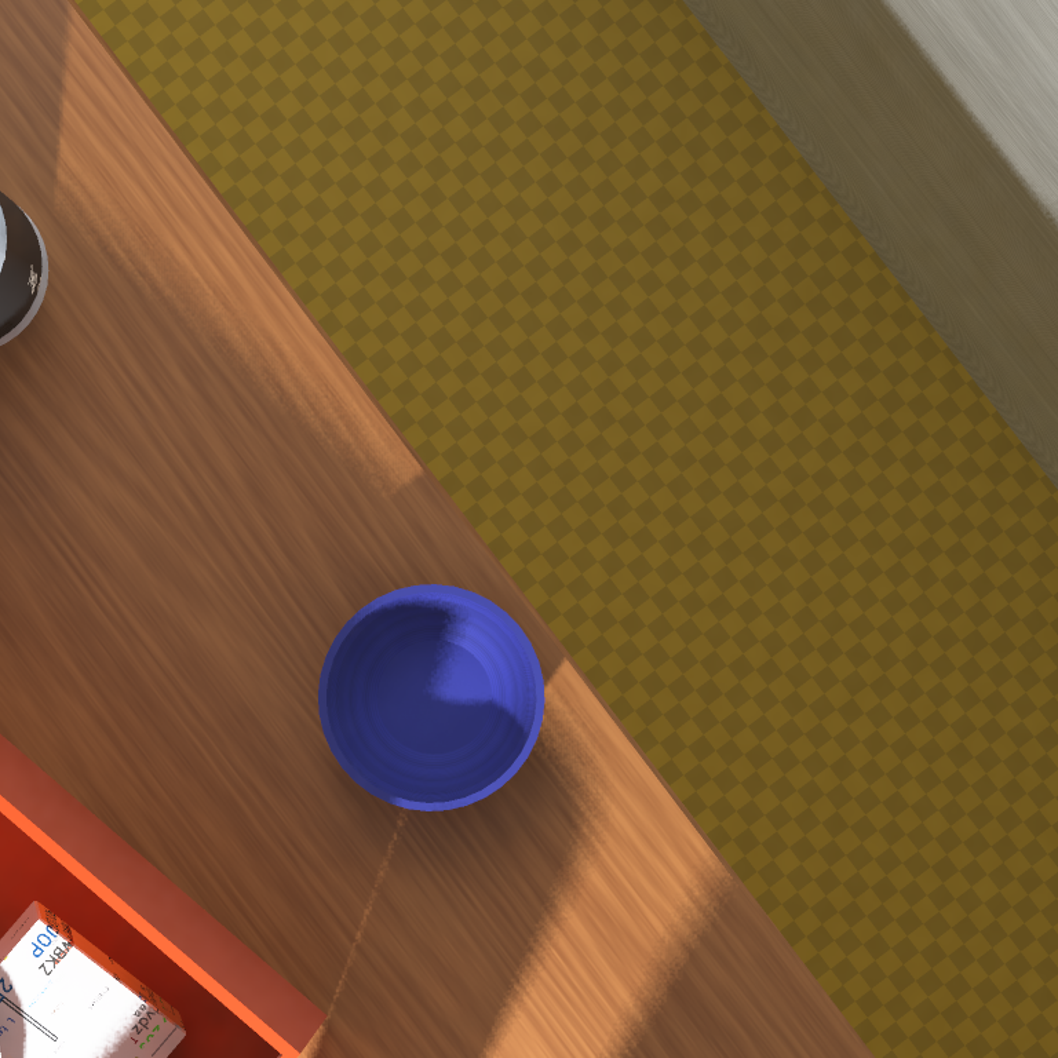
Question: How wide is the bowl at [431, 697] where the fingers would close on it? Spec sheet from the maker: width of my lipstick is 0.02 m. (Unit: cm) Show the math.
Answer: Depth ≈ 119.6 cm
Opposite edges: (318, 697), (543, 697)
Span in pixels = 543 - 318 = 225 px
Focal length ≈ 3250 px
Real span = depth × span in pixels / focal length = 119.6 × 225 / 3250 = 8.3 cm
